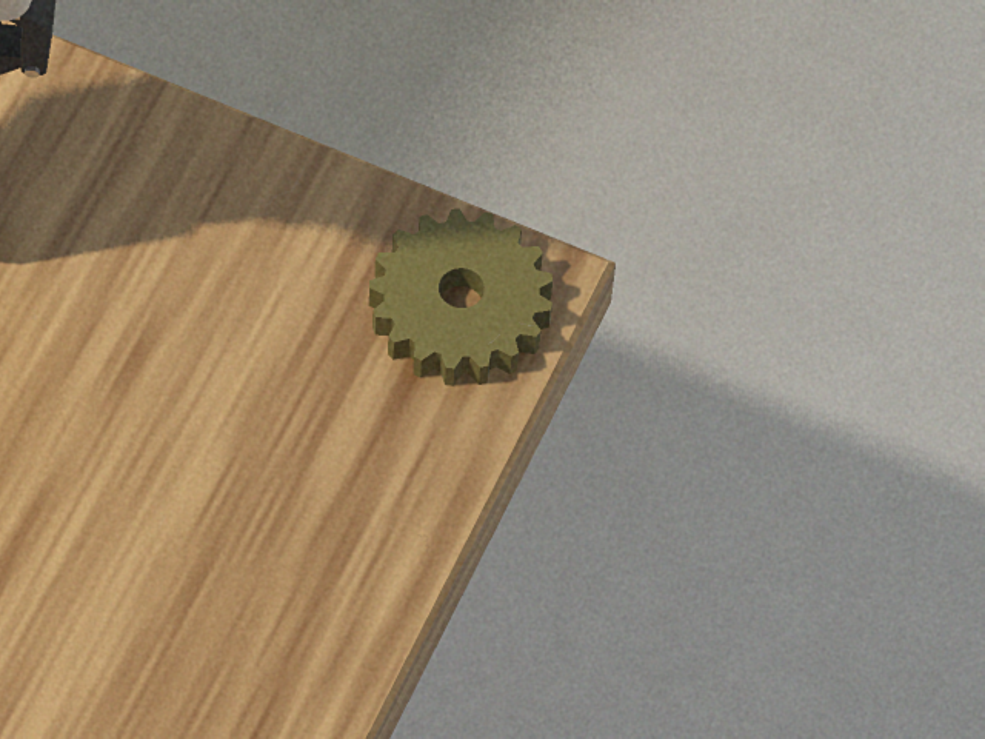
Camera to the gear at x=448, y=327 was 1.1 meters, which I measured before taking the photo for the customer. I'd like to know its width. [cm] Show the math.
Distance from the camera: about 110.0 cm, as given
Opposite edges: (370, 297), (550, 297)
Size in the image = 550 - 370 = 180 px
Focal length: about 4700 px
Actual size = distance from the camera * size in the image / focal length = 110.0 * 180 / 4700 = 4.2 cm
